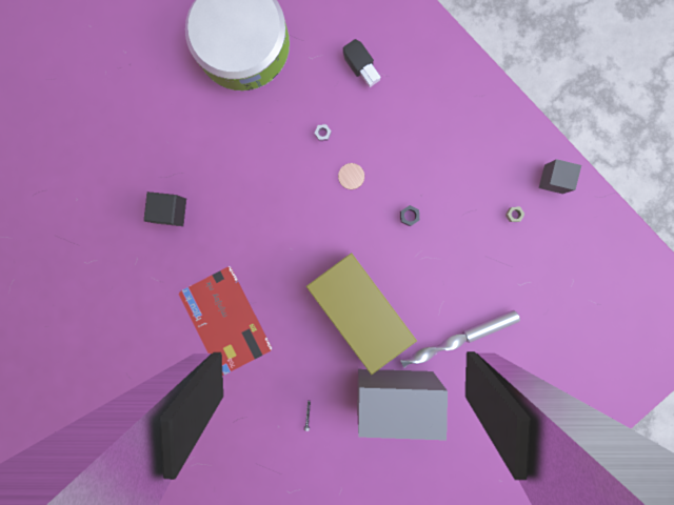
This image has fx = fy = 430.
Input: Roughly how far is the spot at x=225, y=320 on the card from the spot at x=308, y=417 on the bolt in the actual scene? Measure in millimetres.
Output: approximately 114 millimetres
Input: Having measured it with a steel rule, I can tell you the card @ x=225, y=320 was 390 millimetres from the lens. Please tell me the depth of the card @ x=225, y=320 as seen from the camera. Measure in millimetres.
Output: 390 millimetres
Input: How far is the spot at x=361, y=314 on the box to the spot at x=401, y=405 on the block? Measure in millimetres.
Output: approximately 76 millimetres
